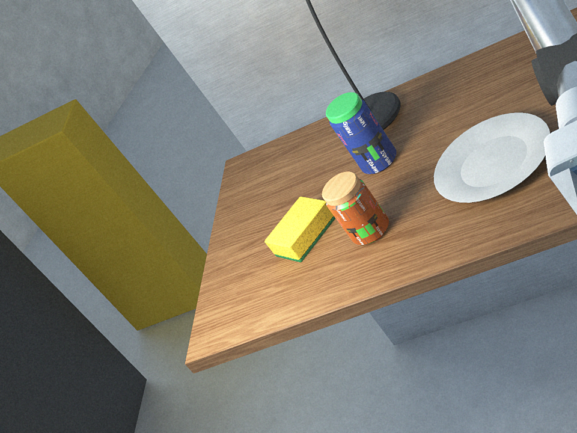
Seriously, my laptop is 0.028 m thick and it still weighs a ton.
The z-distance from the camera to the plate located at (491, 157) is 1.77 m.
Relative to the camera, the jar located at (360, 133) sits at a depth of 1.86 m.
